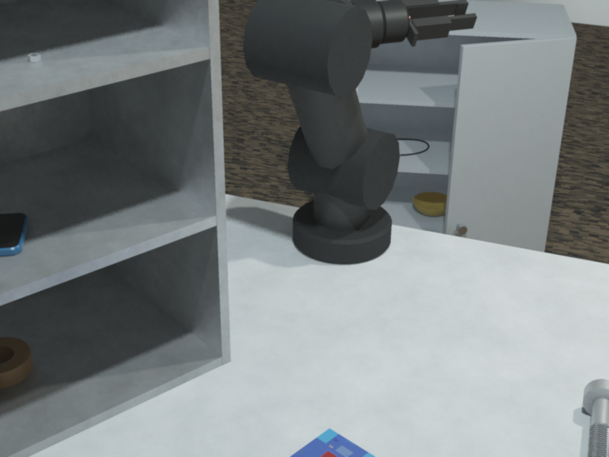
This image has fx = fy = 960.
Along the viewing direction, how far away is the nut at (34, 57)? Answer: The camera is separated from the nut at (34, 57) by 82.4 cm.
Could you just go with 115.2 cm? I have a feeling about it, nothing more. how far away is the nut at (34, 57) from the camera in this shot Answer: The distance from the camera to the nut at (34, 57) is 82.4 cm.
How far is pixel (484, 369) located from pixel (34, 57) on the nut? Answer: As the crow flies, pixel (34, 57) on the nut to pixel (484, 369) is 56.2 cm.
